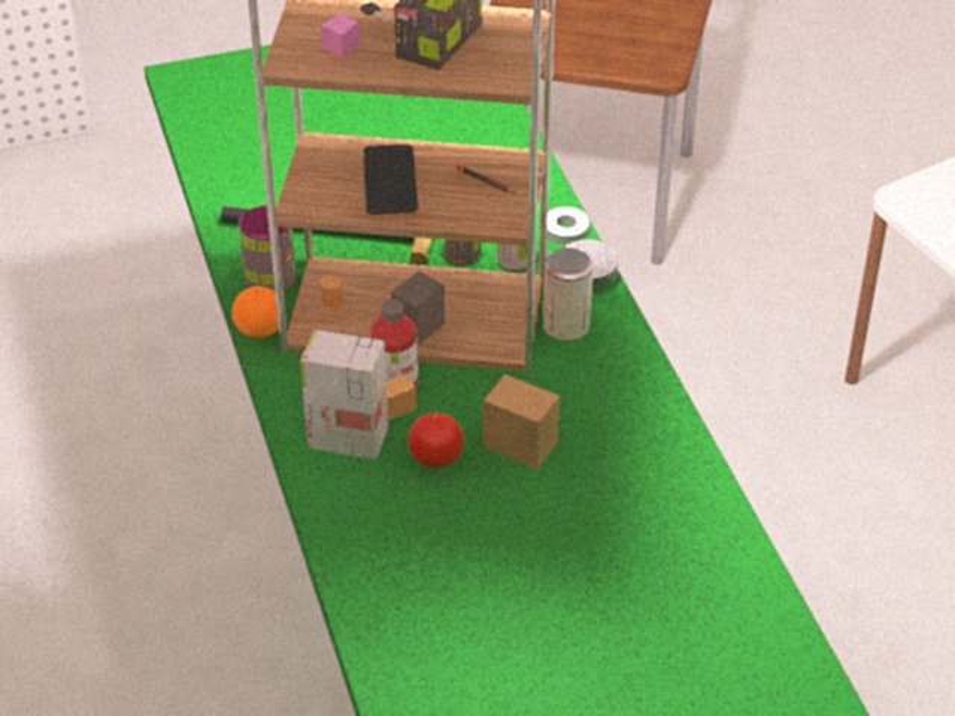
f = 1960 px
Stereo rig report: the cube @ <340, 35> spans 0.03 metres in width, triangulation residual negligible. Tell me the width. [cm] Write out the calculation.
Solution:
Real size ≈ 3.0 cm (as stated)
Answer: 3.0 cm
